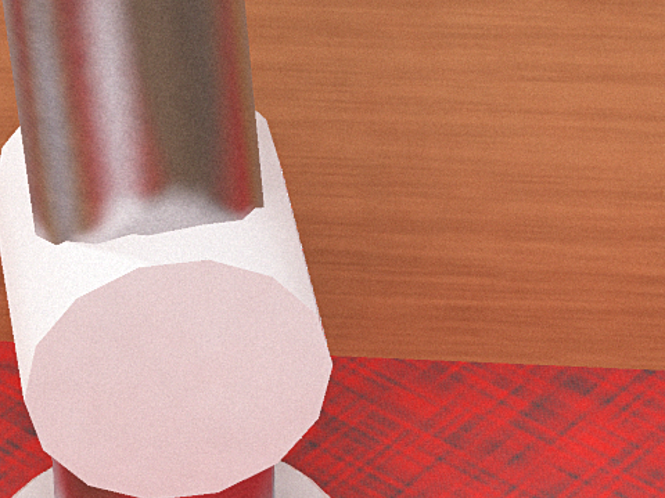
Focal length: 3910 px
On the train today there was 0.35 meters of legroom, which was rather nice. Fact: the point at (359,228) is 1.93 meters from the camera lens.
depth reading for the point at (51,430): 1.66 meters
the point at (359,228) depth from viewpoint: 1.93 meters
